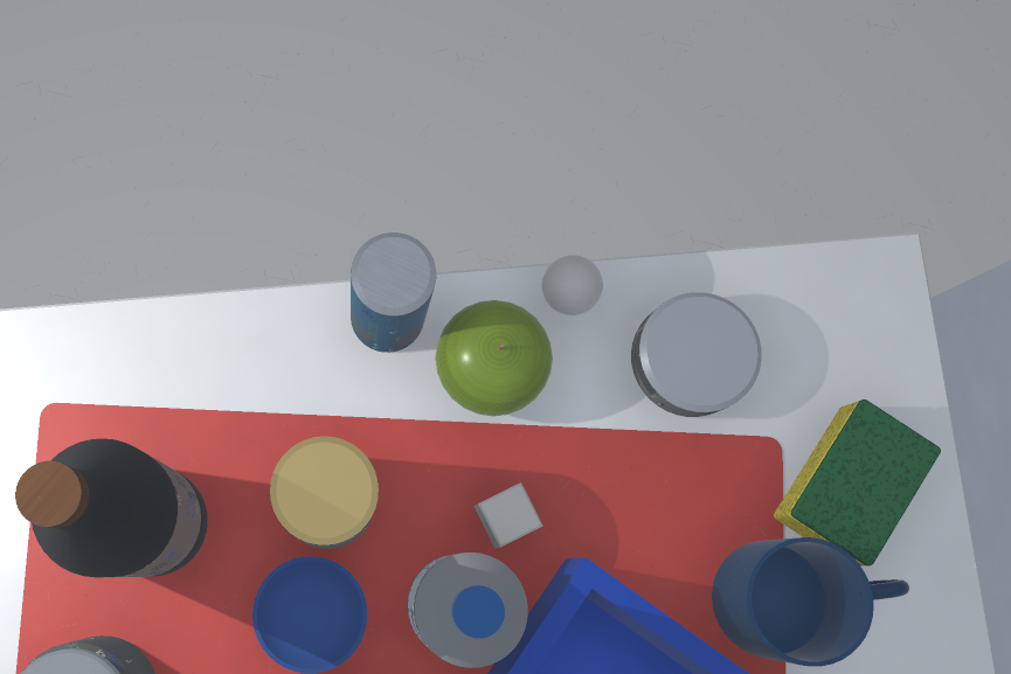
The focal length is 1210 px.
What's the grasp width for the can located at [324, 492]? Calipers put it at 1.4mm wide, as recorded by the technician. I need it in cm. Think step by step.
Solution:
1.4mm can't be right, so I'll go by the picture.
Distance from the camera ≈ 73.2 cm
Edges: (276, 467), (372, 515)
Size in the image = √((372 - 276)² + (515 - 467)²) = 107 px
True size = distance from the camera · size in the image / focal length = 73.2 · 107 / 1210 = 6.5 cm
